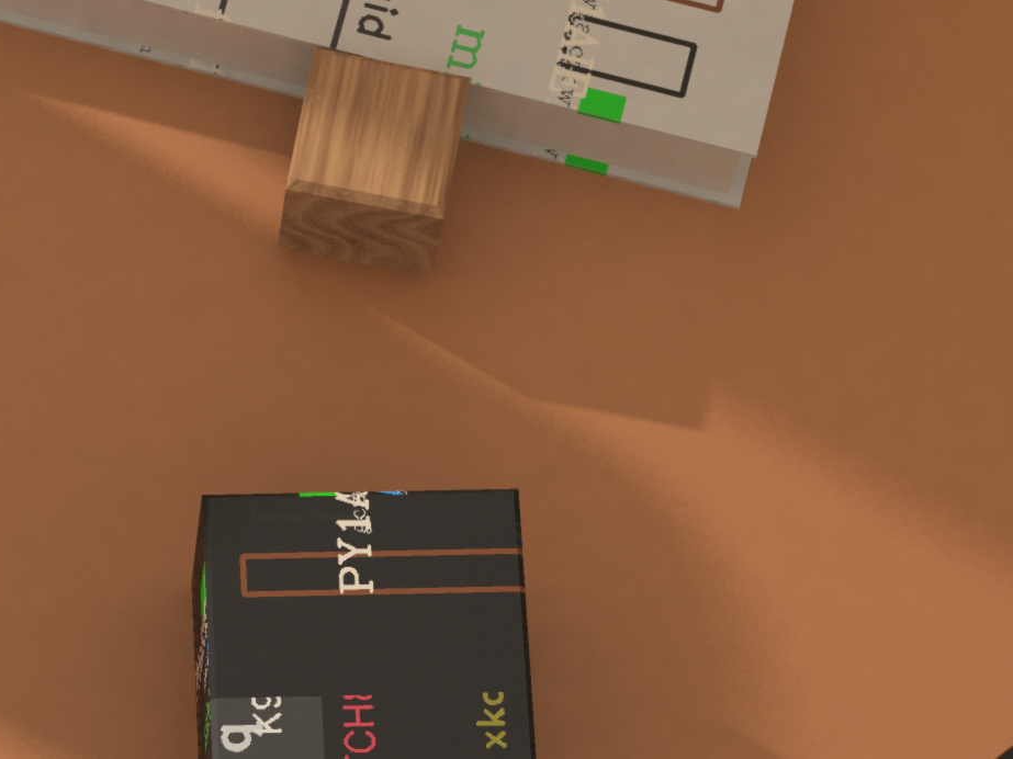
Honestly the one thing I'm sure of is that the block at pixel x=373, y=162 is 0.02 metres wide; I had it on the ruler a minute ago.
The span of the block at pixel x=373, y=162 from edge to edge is 0.02 metres.
